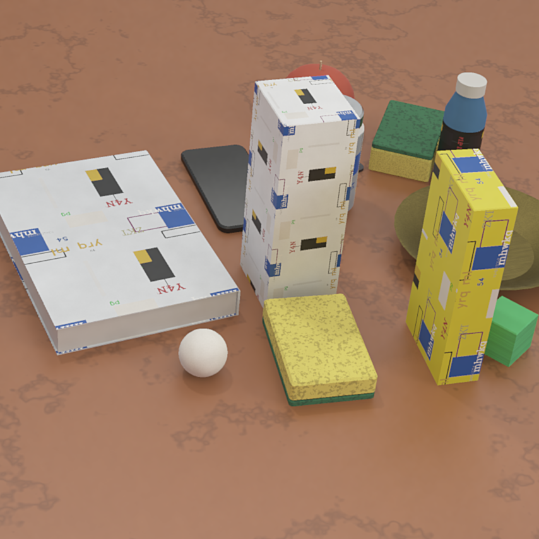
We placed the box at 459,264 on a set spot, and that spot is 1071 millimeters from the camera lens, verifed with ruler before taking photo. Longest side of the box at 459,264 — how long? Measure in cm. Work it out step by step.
Distance from the camera ≈ 107.1 cm (as stated)
Edge pixels: (439, 384), (482, 154)
Size in pixels = √((482 - 439)² + (384 - 154)²) = 234 px
Focal length ≈ 1280 px
Real size = distance from the camera · size in pixels / focal length = 107.1 · 234 / 1280 = 19.6 cm
